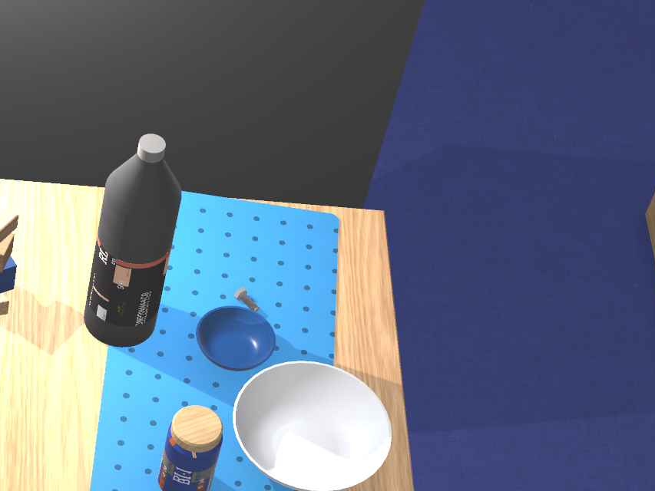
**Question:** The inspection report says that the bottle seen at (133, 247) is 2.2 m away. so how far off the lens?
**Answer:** That's given as 2.2 m.

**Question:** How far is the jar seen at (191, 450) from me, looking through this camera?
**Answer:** Depth: 2.13 m.

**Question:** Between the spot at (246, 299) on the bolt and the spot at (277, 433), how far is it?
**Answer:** Straight line: 0.18 m.

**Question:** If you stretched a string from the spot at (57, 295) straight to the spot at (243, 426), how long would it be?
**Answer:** 0.26 m

